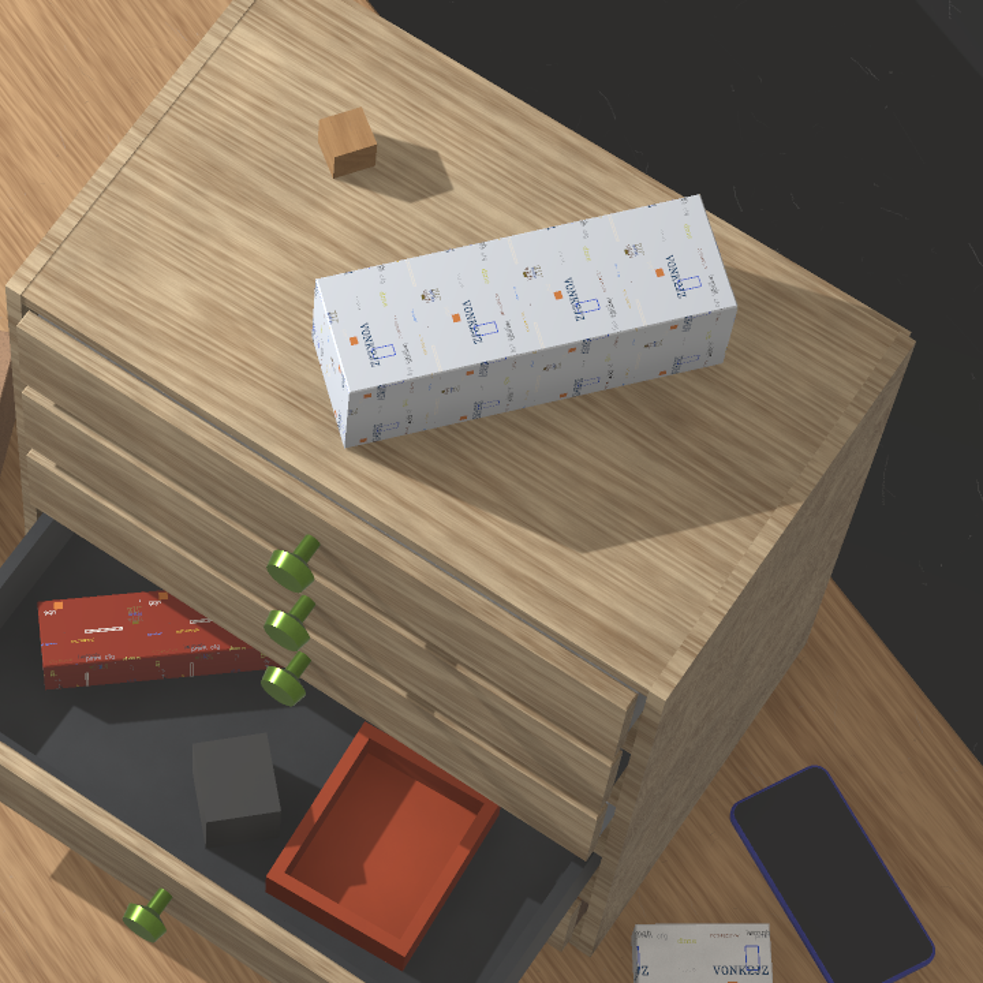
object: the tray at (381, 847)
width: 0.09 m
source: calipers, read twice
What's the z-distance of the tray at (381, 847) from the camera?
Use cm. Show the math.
Physical size ≈ 9.0 cm (as stated)
Edges: (312, 804), (450, 889)
Size in the image = √((450 - 312)² + (889 - 804)²) = 162 px
Focal length ≈ 4210 px
Depth = focal length × physical size / size in the image = 4210 × 9.0 / 162 = 233.9 cm
